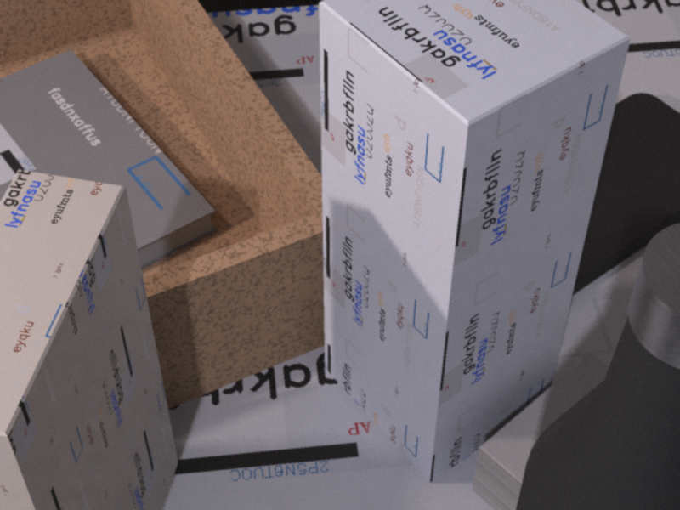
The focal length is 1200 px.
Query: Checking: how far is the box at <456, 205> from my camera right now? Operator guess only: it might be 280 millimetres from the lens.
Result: 368 millimetres.
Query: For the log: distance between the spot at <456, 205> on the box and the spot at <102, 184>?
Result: 110 millimetres.
